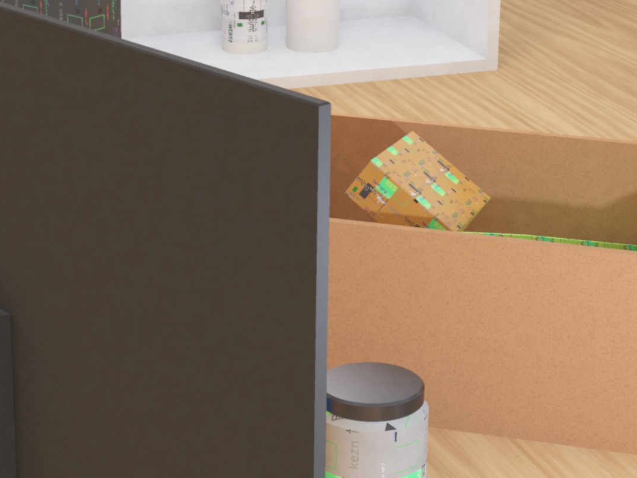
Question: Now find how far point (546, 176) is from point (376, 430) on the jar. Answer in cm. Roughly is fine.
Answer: 48 centimetres

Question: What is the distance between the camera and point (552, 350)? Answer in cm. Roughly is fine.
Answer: 169 centimetres

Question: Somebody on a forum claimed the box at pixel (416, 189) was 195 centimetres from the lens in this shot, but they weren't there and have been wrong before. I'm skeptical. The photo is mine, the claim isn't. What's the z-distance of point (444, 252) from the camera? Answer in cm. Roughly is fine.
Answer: 169 centimetres

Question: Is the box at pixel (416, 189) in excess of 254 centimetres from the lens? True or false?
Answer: false

